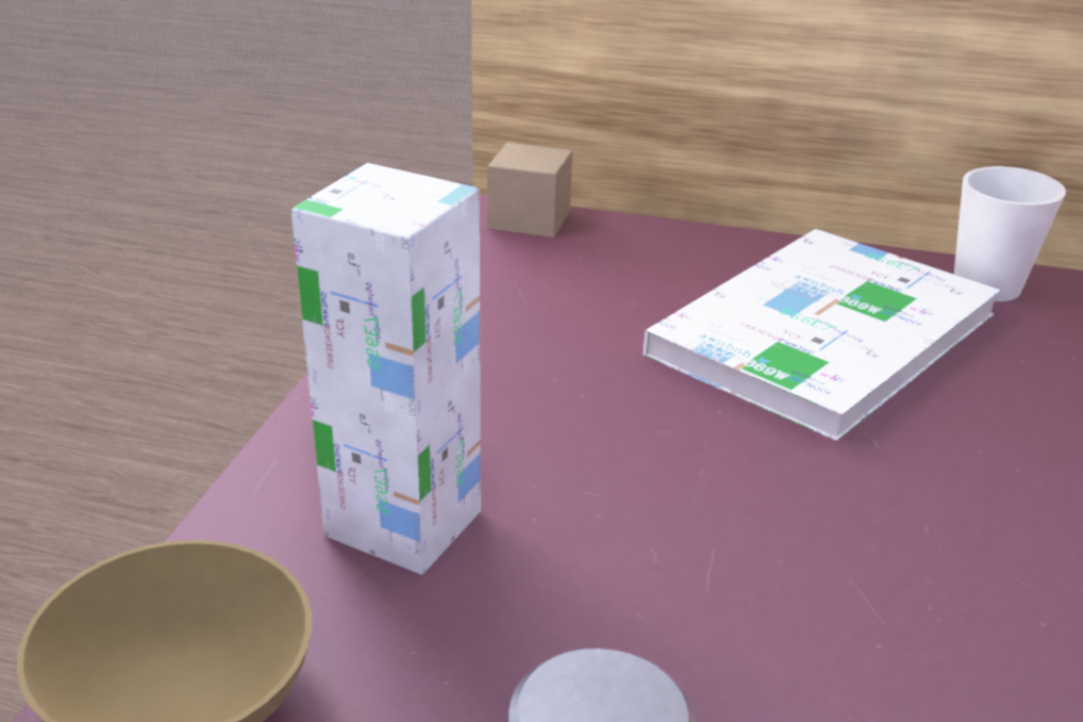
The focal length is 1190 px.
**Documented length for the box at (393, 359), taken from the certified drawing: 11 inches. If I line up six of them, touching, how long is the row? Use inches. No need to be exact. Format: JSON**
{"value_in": 66}

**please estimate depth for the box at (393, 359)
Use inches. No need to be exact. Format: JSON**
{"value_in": 30}

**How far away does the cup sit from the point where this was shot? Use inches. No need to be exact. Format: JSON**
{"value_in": 44}

